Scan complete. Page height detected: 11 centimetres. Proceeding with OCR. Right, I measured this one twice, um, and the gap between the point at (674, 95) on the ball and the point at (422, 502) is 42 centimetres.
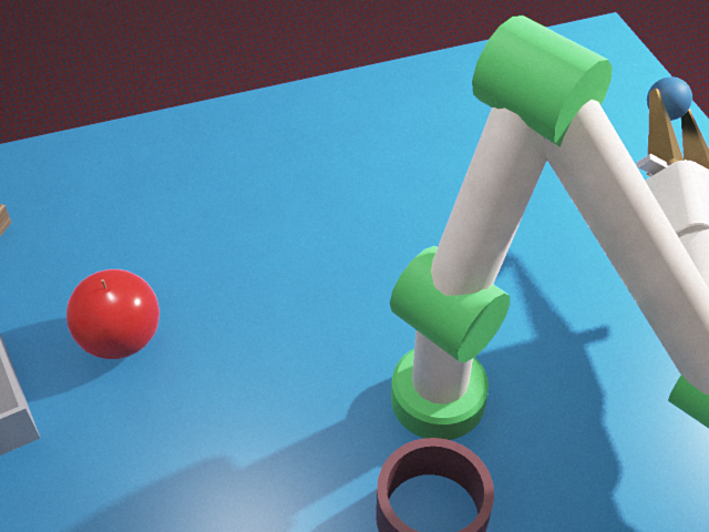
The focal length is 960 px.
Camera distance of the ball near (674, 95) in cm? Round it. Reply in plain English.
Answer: The camera is 85 centimetres from the ball near (674, 95).
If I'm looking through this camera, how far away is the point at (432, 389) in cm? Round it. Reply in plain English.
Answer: Depth: 79 centimetres.
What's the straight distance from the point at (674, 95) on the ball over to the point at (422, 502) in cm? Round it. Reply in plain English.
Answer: 42 centimetres
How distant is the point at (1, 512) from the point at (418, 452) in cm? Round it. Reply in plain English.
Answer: Straight line: 34 centimetres.
